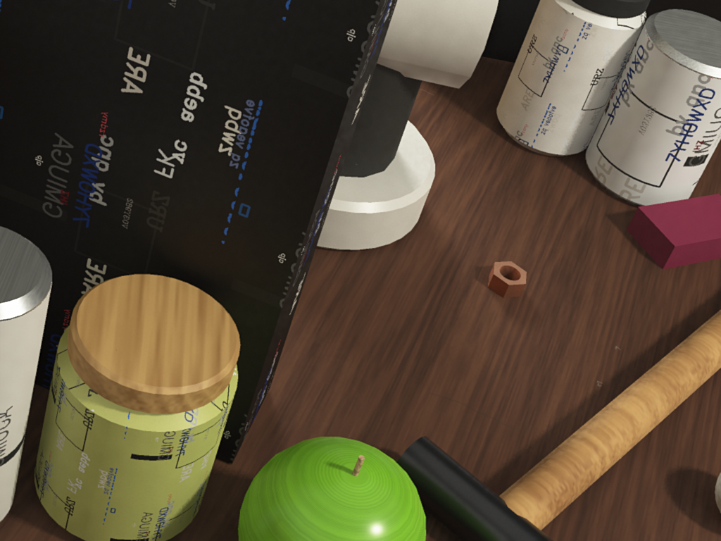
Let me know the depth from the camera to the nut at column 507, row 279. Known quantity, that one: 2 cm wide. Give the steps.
Actual size: about 2.0 cm, as given
Edges: (491, 272), (523, 287)
Apparent size = sqrt((523 - 491)^2 + (287 - 272)^2) = 35 px
Focal length: about 1410 px
Distance = focal length * actual size / apparent size = 1410 * 2.0 / 35 = 80.6 cm
